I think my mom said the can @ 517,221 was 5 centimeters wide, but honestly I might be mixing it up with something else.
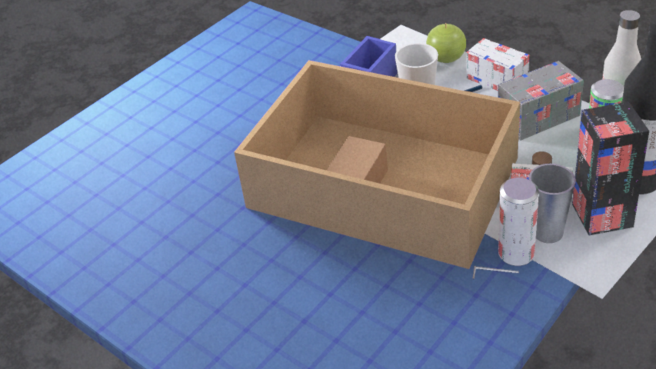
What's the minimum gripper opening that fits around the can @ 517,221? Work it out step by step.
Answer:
Depth ≈ 123.1 cm
Edge pixels: (499, 221), (536, 222)
Apparent size = sqrt((536 - 499)^2 + (222 - 221)^2) = 37 px
Focal length ≈ 870 px
True size = depth * apparent size / focal length = 123.1 * 37 / 870 = 5.2 cm
